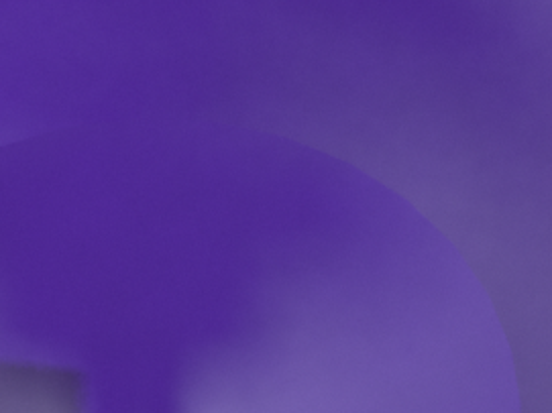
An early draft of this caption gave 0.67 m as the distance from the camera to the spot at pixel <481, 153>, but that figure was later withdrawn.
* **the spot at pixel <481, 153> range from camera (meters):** 0.143
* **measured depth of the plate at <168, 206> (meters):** 0.141
